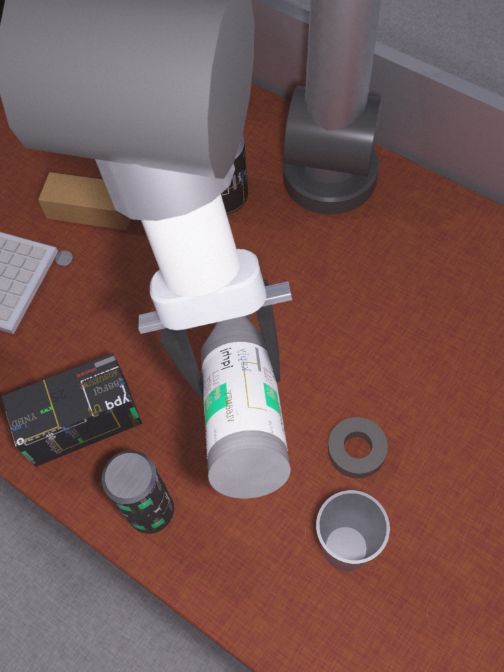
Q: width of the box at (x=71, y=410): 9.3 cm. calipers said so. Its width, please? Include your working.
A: True size = 9.3 cm, as given
There's nothing to calculate: the width is 9.3 cm.
